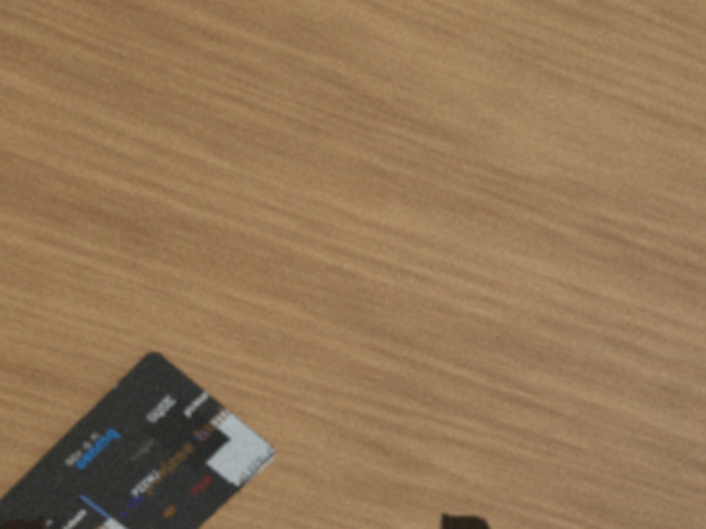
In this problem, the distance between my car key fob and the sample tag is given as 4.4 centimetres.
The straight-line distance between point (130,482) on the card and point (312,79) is 13.9 centimetres.
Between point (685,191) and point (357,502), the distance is 14.1 centimetres.
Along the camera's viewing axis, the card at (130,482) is 27.7 centimetres out.
